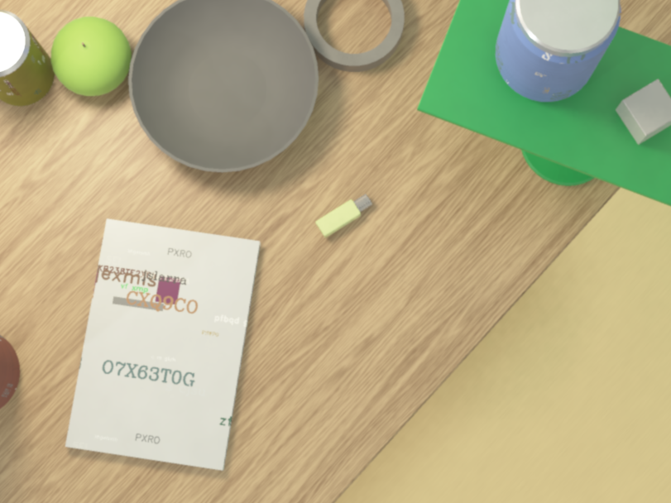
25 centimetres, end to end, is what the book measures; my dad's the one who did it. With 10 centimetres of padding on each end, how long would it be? 45 centimetres
